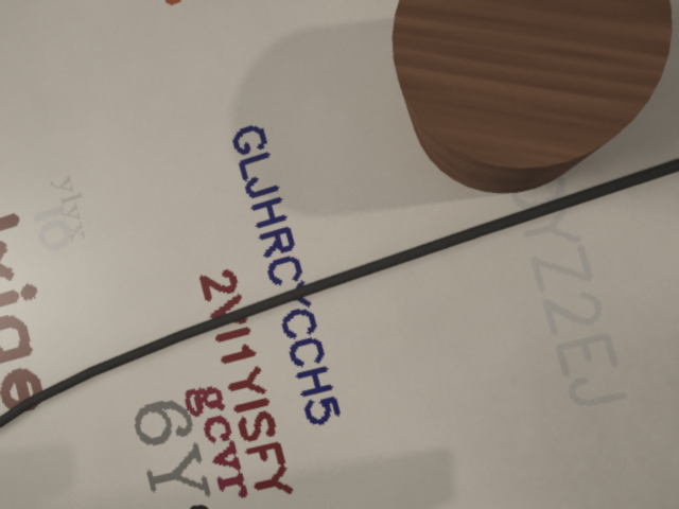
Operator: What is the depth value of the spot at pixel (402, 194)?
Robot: It's 0.16 m away.
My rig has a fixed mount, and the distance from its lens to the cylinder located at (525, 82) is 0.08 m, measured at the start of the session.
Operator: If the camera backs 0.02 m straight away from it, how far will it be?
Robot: That would be 0.1 m.
